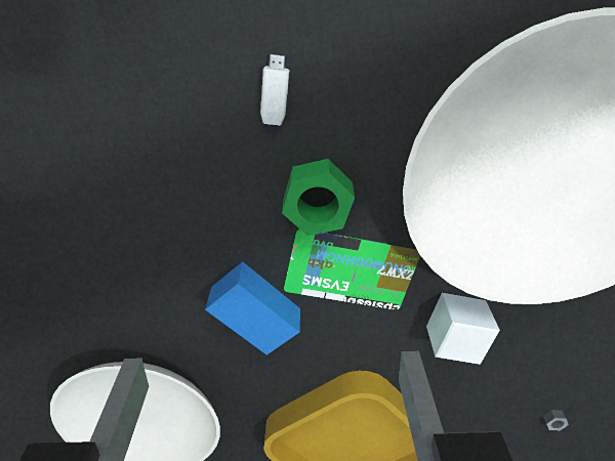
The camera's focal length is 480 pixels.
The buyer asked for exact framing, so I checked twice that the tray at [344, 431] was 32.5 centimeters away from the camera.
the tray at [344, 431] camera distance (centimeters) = 32.5
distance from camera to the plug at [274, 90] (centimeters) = 20.2
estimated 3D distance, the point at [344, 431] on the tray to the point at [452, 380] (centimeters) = 8.1
